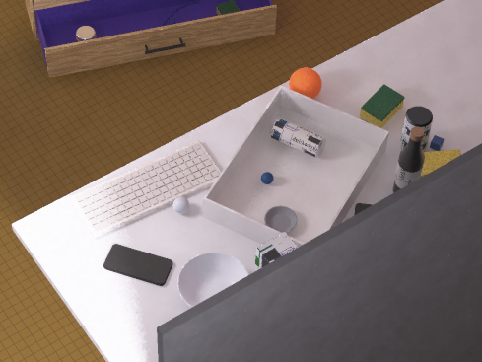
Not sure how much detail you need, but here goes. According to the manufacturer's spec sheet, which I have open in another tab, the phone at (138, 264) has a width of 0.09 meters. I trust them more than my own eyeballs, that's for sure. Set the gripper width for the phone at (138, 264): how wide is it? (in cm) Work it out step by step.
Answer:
Physical size ≈ 9.0 cm (as stated)
No estimate is needed, so the answer is 9.0 cm.
